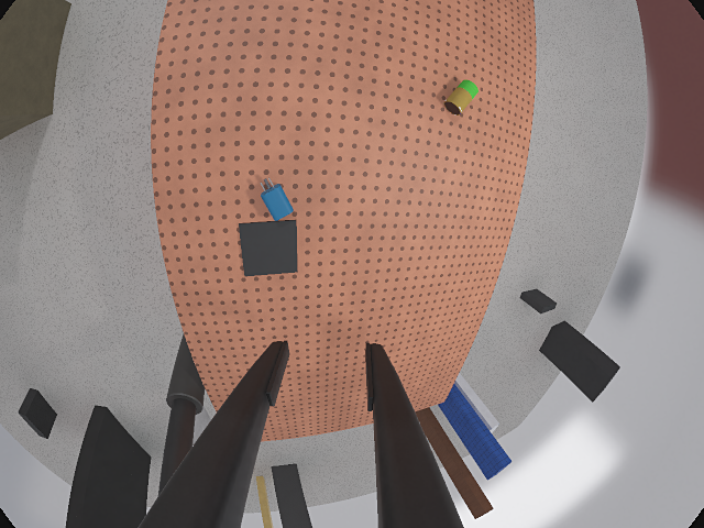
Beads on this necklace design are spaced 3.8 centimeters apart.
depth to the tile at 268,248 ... 39.1 centimeters
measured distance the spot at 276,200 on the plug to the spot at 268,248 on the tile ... 8.3 centimeters
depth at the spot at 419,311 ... 55.4 centimeters
